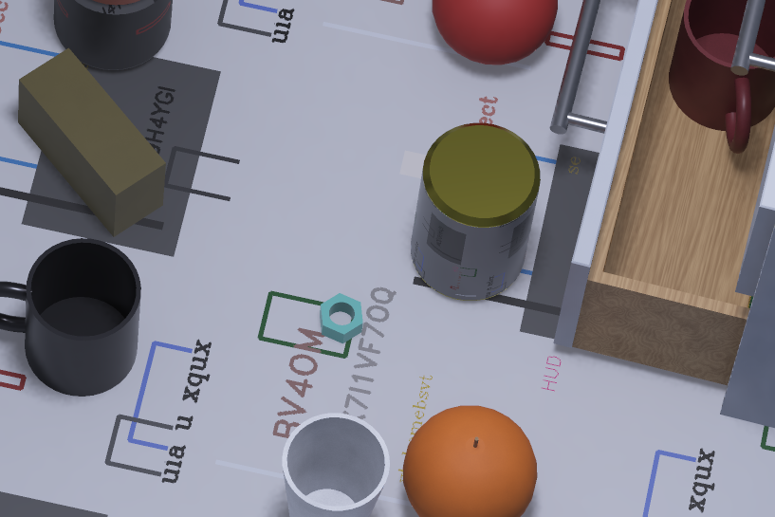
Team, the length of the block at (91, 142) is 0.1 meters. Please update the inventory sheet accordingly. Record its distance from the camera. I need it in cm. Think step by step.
Real size = 10.0 cm, as given
Endpoints: (32, 71), (150, 213)
Size in pixels = sqrt((150 - 32)^2 + (213 - 71)^2) = 185 px
Focal length ≈ 5240 px
Depth = focal length * real size / size in pixels = 5240 * 10.0 / 185 = 283.2 cm
